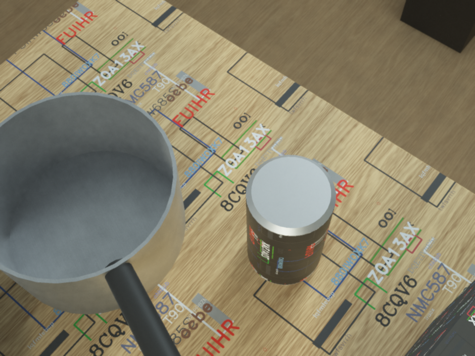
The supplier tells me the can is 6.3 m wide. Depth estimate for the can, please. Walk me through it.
6.3 m can't be right, so I'll go by the picture.
Real size ~ 6.3 cm
Edge pixels: (246, 220), (330, 220)
Size in pixels = 330 - 246 = 84 px
Focal length ~ 610 px
Distance = focal length * real size / size in pixels = 610 * 6.3 / 84 = 45.8 cm
